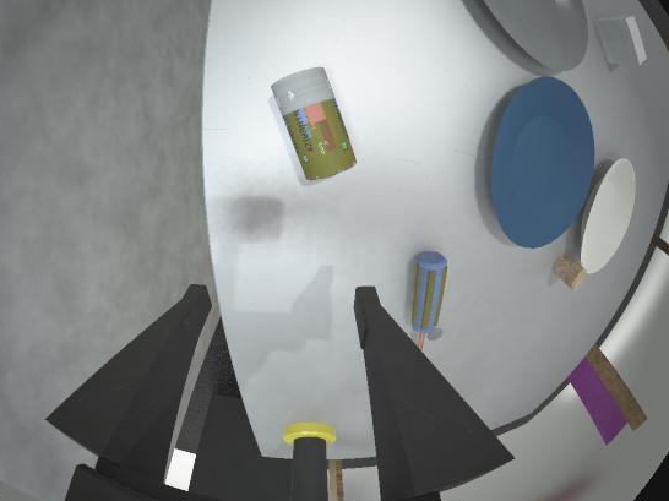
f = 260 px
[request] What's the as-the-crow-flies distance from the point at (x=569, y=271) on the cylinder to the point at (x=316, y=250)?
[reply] 0.285 m
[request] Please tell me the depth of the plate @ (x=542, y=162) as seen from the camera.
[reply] 0.17 m
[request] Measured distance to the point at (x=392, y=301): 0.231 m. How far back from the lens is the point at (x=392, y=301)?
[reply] 0.231 m
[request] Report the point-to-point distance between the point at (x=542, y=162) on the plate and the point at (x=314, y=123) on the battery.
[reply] 0.203 m
